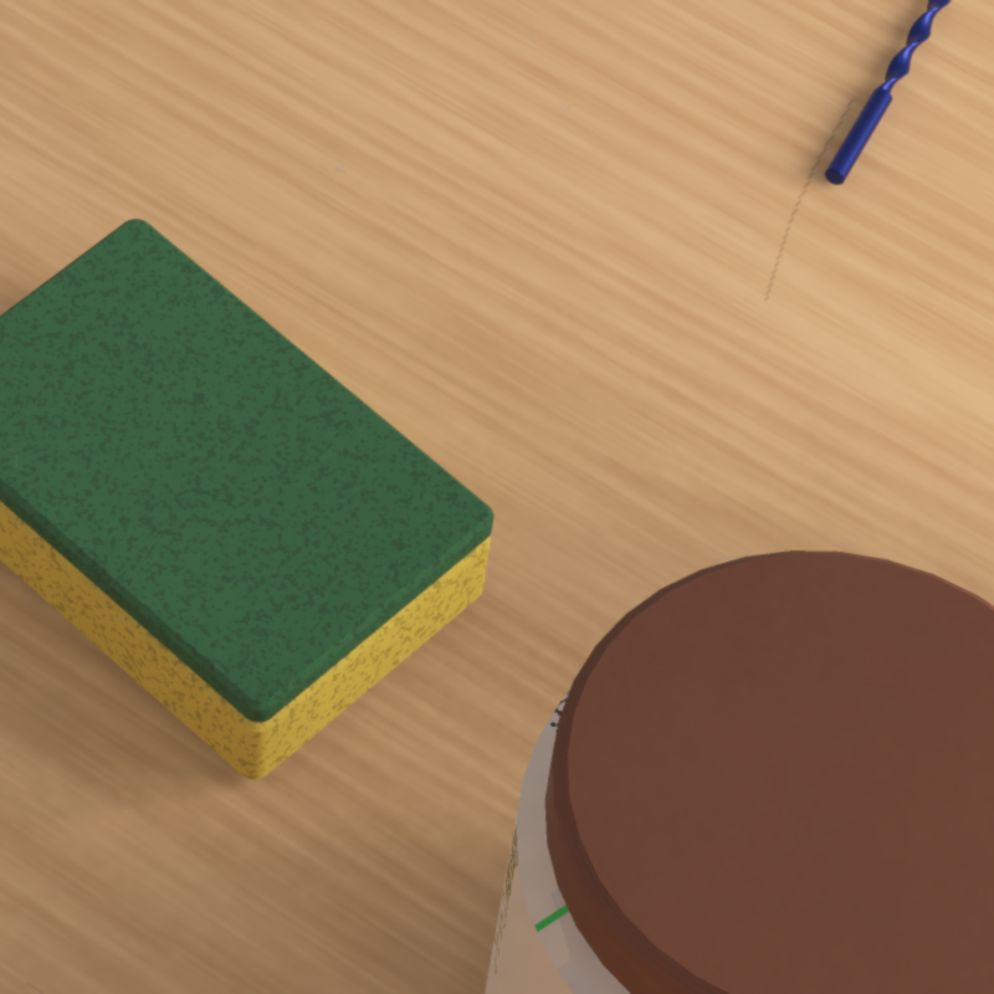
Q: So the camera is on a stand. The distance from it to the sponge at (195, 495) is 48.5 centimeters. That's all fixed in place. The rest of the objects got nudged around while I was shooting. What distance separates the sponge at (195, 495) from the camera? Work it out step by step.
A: Distance ≈ 48.5 cm (as stated)
So the depth is 48.5 cm.
